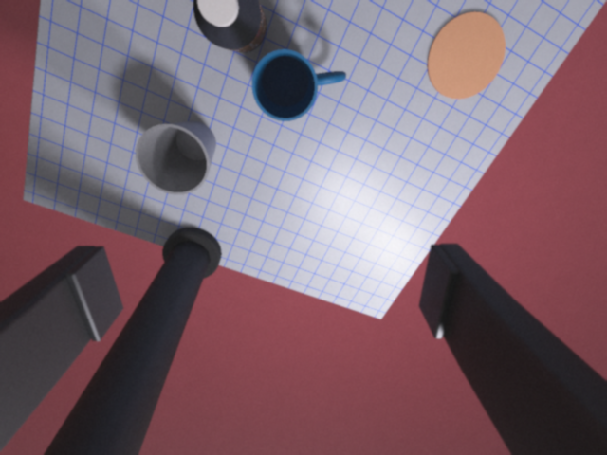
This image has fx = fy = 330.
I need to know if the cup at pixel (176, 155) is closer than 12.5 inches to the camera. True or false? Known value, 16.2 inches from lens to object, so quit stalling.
false
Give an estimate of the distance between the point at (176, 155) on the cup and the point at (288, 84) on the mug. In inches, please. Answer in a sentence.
The straight-line distance between the point at (176, 155) on the cup and the point at (288, 84) on the mug is 6.5 inches.
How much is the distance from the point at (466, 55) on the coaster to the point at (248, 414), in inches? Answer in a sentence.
The point at (466, 55) on the coaster and the point at (248, 414) are 77.2 inches apart.
